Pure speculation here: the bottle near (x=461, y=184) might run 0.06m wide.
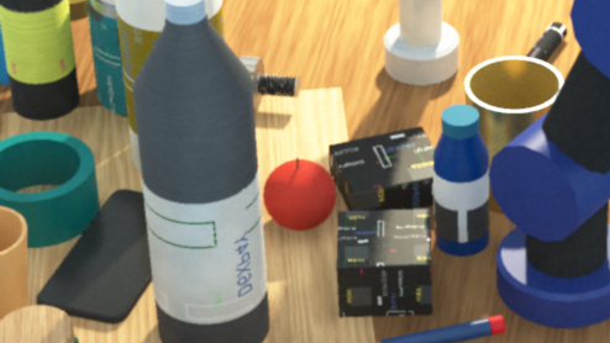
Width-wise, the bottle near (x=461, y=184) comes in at 0.04m.
